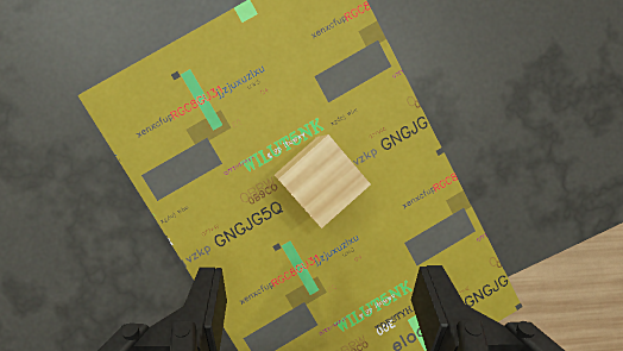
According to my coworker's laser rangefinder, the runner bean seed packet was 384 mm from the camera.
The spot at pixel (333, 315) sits 242 mm from the camera.
